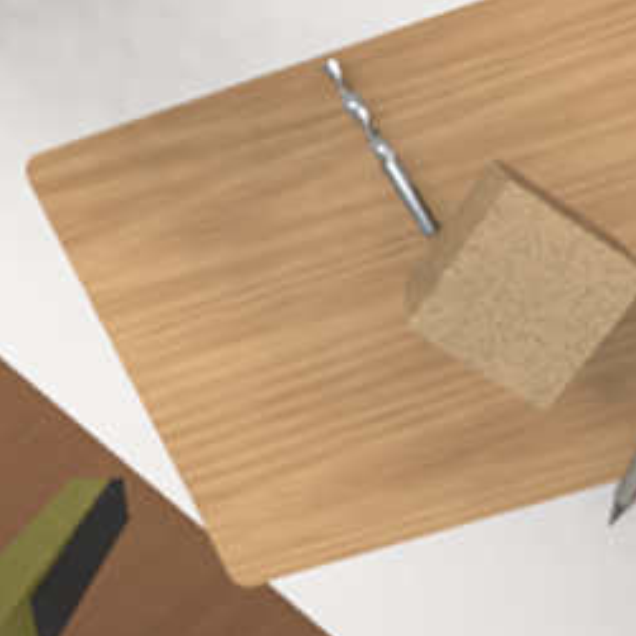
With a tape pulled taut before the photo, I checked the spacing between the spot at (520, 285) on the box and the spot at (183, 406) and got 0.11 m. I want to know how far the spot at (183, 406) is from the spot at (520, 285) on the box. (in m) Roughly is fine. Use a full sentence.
The segment joining the spot at (520, 285) on the box and the spot at (183, 406) has a length of 0.11 m.
